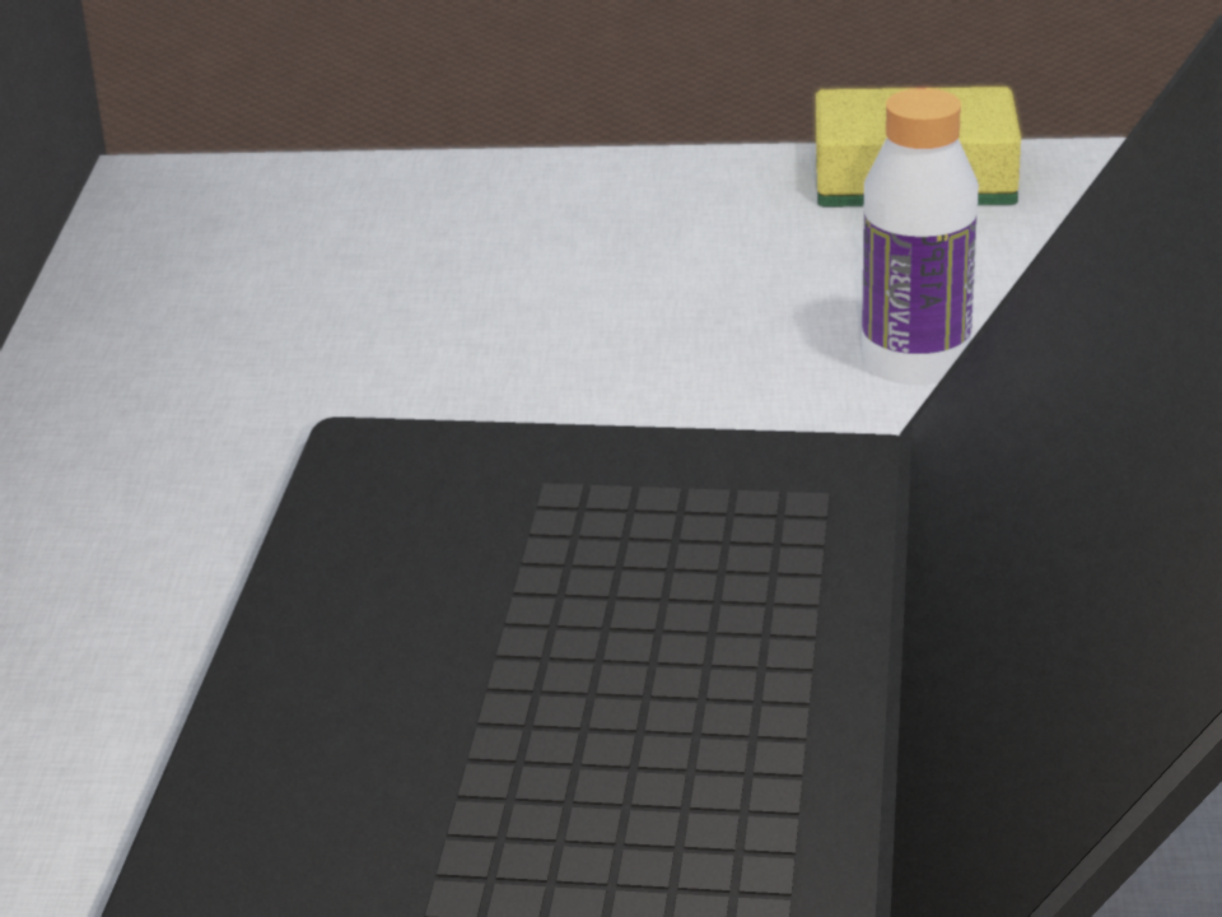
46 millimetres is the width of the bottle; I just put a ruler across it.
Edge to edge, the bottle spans 46 millimetres.
